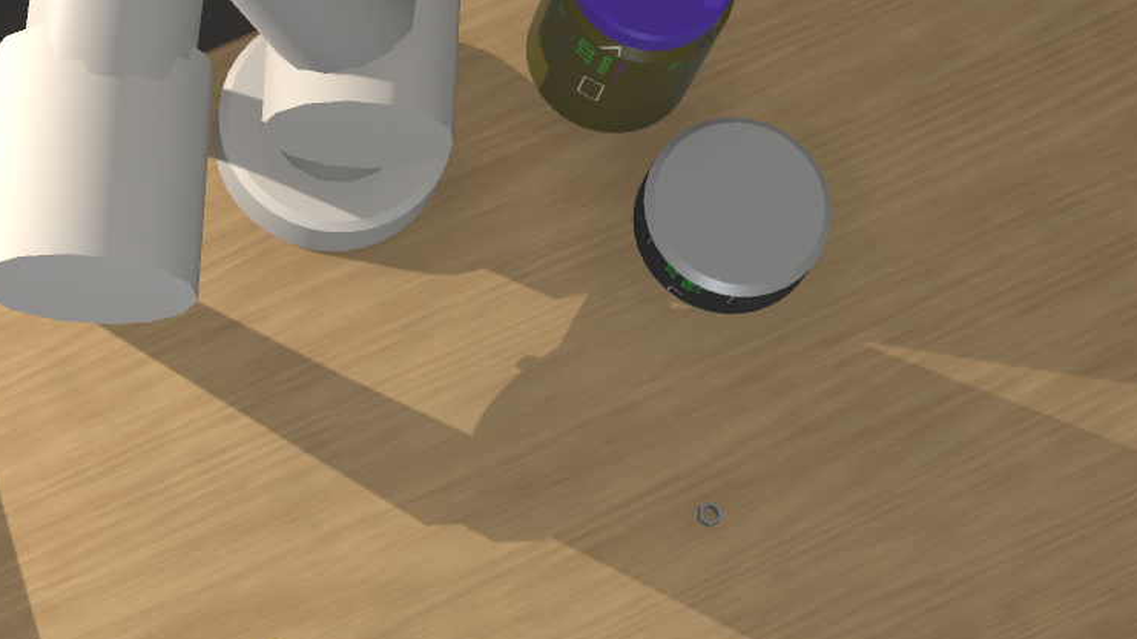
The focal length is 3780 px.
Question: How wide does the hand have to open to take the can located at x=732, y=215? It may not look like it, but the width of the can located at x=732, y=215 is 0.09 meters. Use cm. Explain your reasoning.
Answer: True size = 9.0 cm, as given
There's nothing to calculate: the width is 9.0 cm.
